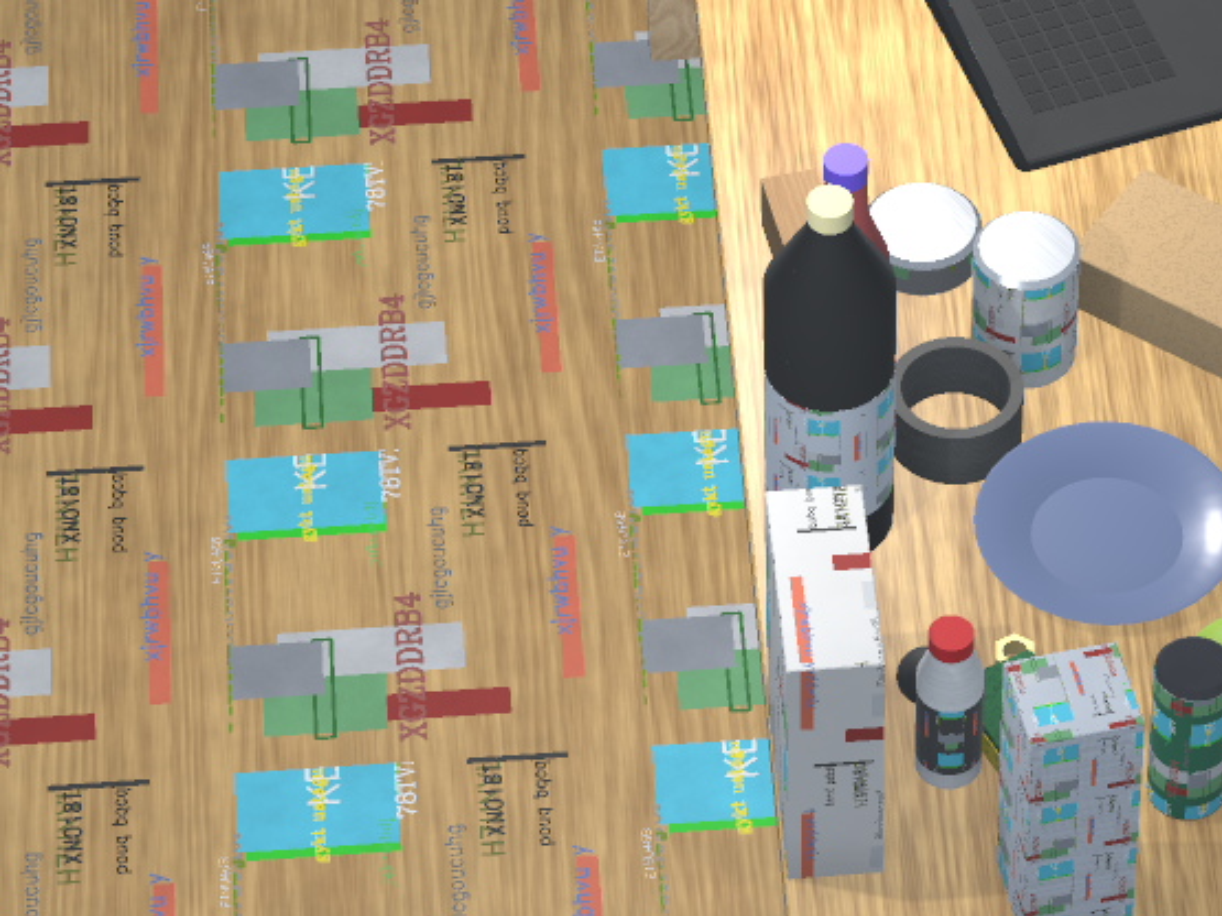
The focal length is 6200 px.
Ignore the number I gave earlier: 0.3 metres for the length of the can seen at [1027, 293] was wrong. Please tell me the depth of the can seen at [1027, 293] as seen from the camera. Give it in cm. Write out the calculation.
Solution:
Physical size ≈ 11.1 cm
Endpoints: (1021, 370), (1028, 212)
Size in pixels = √((1028 - 1021)² + (370 - 212)²) = 158 px
Depth = focal length · physical size / size in pixels = 6200 · 11.1 / 158 = 435.6 cm
